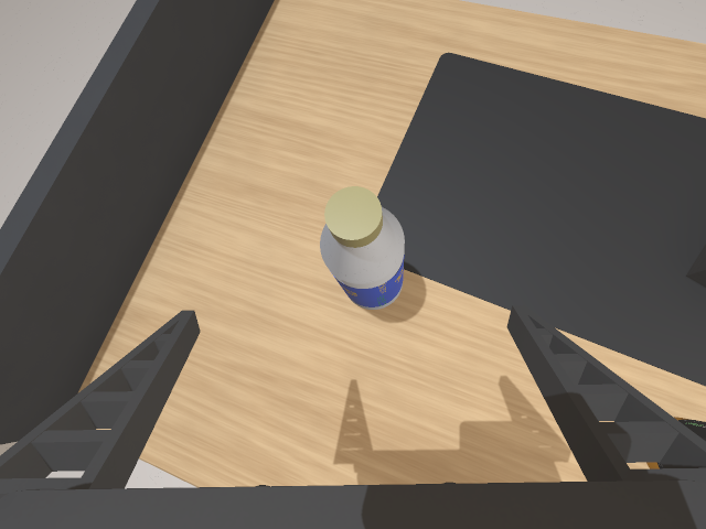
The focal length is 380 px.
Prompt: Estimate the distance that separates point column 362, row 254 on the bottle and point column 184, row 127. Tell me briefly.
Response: About 0.272 m.

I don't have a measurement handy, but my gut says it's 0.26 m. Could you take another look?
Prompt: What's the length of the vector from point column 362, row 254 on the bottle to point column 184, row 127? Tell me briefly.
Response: About 0.272 m apart.

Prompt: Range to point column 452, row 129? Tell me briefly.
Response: Roughly 0.384 m.

